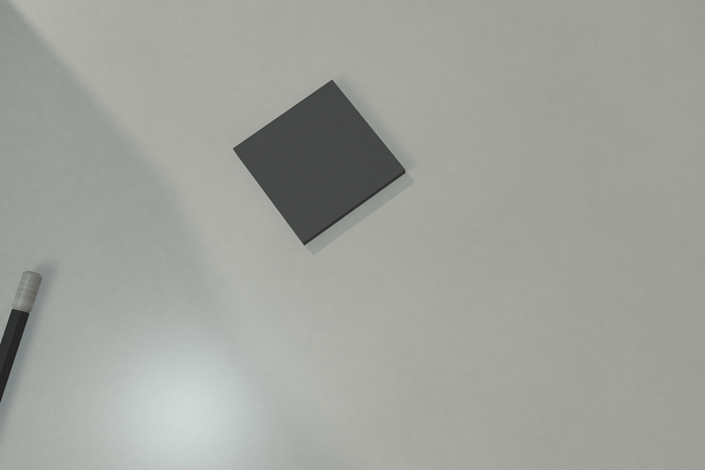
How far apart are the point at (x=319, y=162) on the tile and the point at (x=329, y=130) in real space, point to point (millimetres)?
13

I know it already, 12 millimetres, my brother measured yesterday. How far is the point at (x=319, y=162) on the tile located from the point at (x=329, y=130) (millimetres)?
12

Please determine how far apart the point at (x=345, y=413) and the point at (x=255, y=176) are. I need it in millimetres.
84

